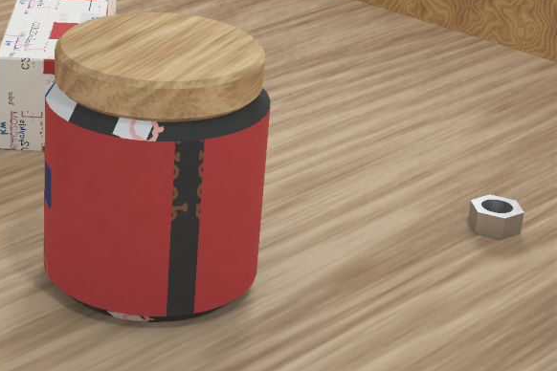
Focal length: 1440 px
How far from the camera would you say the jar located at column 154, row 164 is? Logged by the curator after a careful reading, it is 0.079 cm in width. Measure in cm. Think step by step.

0.079 cm can't be right, so I'll go by the picture.
Physical size ≈ 7.9 cm
Edge pixels: (45, 165), (264, 168)
Size in the image = √((264 - 45)² + (168 - 165)²) = 219 px
Depth = focal length · physical size / size in the image = 1440 · 7.9 / 219 = 51.9 cm
